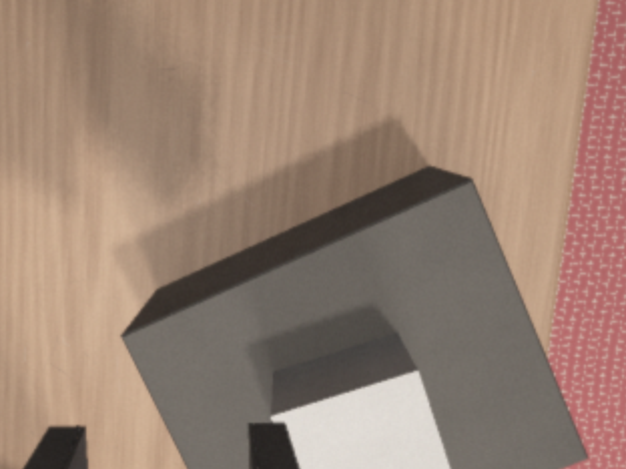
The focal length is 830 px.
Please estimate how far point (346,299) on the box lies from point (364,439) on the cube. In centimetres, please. 4.9 centimeters
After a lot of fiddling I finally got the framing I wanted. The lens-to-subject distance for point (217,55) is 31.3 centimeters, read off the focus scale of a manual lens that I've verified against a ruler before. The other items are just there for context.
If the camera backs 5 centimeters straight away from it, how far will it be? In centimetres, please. 36.3 centimeters
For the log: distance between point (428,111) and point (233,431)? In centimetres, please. 14.1 centimeters
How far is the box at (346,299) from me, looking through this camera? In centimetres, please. 25 centimeters
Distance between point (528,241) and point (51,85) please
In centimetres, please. 19.1 centimeters
